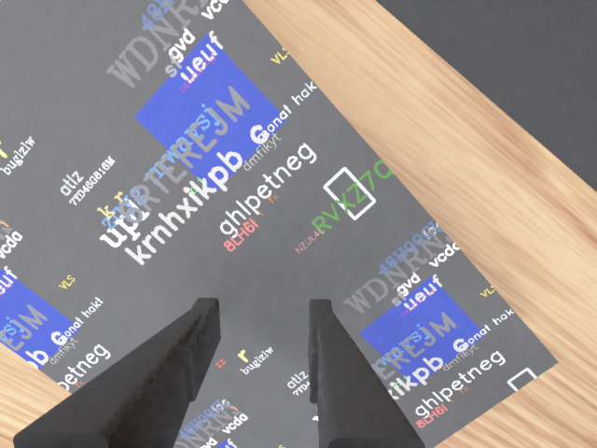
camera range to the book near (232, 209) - 128 millimetres
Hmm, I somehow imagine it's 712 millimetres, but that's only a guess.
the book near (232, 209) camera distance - 128 millimetres
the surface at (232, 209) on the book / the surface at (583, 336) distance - 191 millimetres
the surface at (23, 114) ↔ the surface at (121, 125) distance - 33 millimetres
